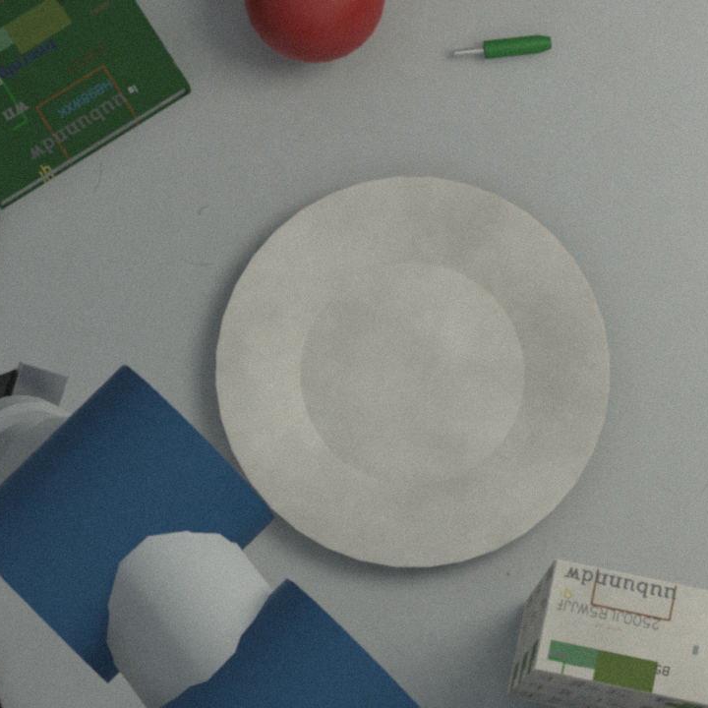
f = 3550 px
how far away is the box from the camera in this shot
170 centimeters
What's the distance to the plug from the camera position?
203 centimeters
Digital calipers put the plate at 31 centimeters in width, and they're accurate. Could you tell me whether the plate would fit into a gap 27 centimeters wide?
no
